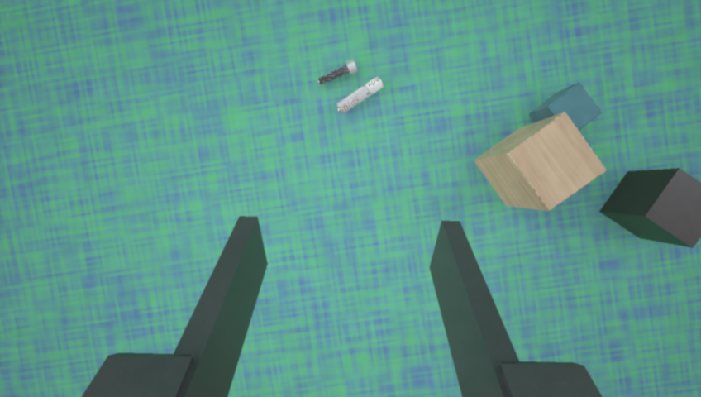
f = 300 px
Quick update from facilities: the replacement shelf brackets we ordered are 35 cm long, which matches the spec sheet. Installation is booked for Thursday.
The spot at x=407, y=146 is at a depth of 28 cm.
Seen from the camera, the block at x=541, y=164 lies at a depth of 22 cm.
